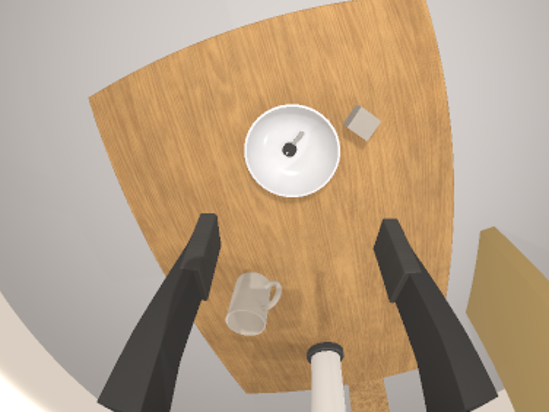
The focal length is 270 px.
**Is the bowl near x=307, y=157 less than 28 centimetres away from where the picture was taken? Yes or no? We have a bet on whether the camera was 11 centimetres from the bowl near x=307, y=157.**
no

